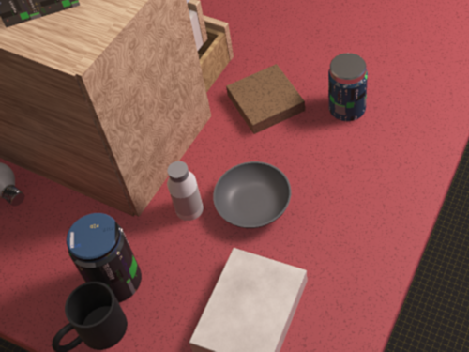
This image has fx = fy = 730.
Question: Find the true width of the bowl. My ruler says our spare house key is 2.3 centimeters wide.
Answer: Roughly 12 centimeters.

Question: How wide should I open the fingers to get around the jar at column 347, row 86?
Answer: Roughly 6.2 centimeters.

